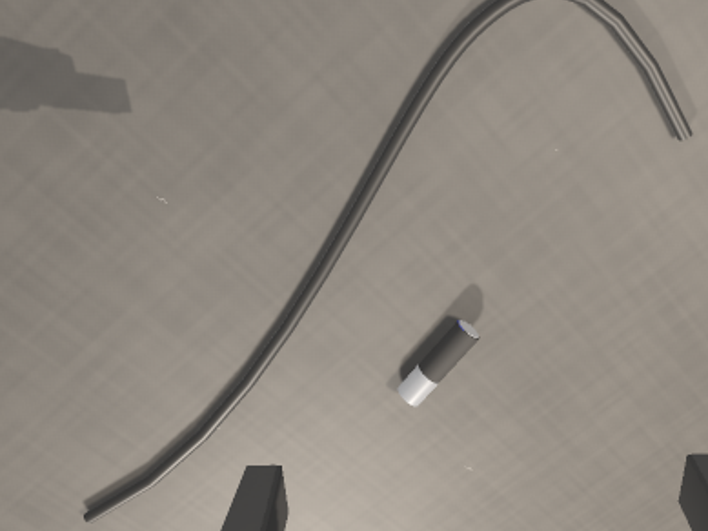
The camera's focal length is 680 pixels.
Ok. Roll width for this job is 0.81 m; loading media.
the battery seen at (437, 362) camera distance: 0.34 m.
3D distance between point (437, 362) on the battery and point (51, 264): 0.19 m.
